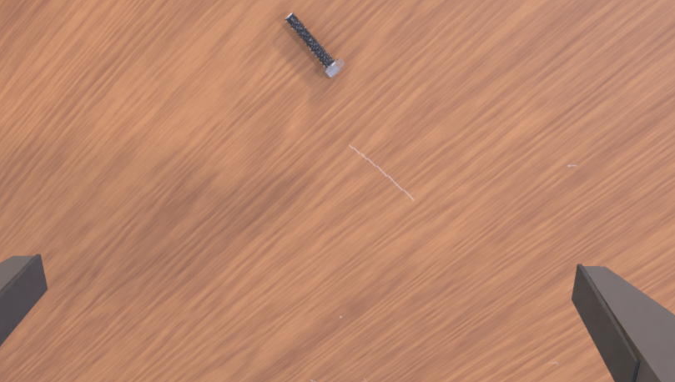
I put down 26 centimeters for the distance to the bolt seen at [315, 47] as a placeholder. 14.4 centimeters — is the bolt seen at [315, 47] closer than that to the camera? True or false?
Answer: False.
